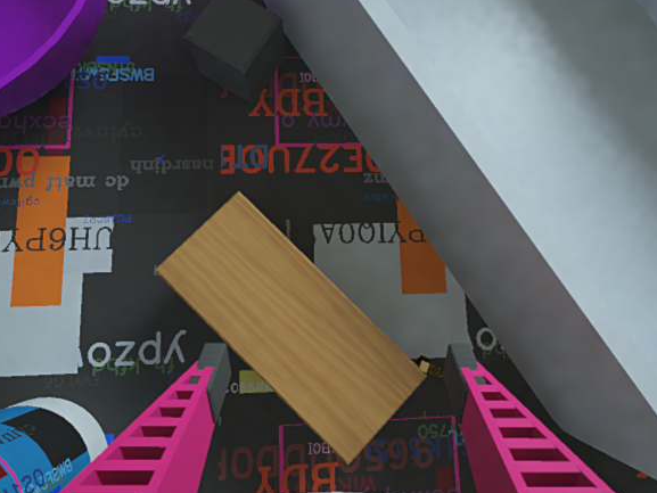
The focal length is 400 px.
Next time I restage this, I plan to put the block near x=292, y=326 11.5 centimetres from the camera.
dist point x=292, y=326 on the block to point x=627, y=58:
24 centimetres
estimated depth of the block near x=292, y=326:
16.1 centimetres
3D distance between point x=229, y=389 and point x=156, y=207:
9.7 centimetres
